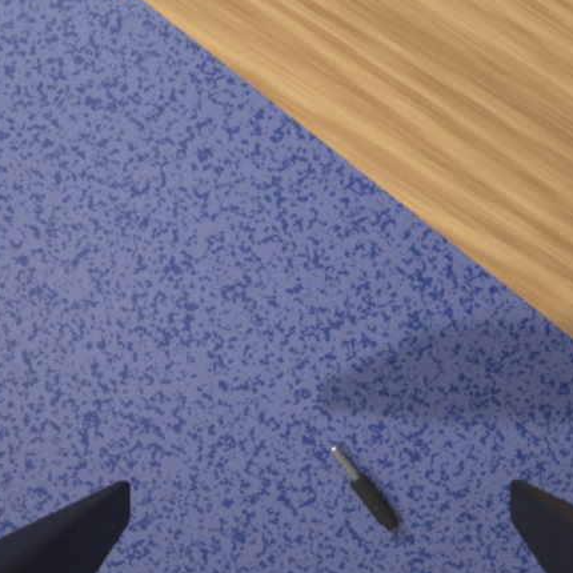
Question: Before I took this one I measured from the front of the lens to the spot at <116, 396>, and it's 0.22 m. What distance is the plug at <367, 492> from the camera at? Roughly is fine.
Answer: The camera is 0.21 m from the plug at <367, 492>.

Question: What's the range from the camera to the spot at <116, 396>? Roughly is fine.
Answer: 0.22 m.

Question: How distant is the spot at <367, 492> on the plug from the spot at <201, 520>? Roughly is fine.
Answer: I get 0.08 m.

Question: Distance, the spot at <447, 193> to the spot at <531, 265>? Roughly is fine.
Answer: Straight line: 0.05 m.

